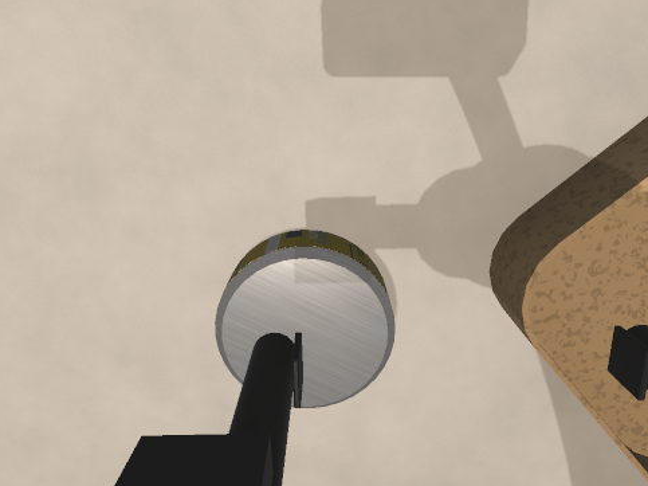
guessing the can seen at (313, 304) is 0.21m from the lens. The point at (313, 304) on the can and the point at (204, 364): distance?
Roughly 0.088m
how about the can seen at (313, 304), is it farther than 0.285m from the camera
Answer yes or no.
No
